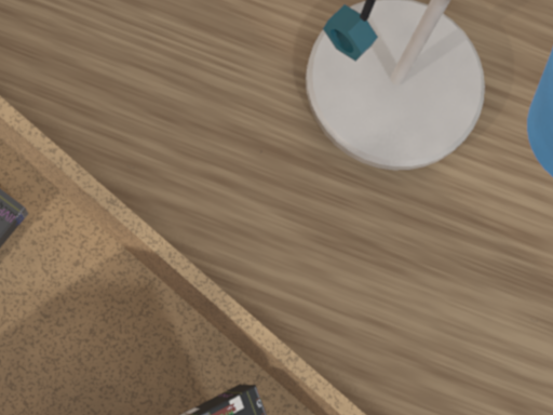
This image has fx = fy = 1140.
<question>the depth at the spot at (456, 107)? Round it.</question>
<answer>roughly 29 inches</answer>
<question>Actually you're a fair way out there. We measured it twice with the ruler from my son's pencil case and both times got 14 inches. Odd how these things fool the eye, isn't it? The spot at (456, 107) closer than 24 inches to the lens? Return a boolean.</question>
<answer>true</answer>
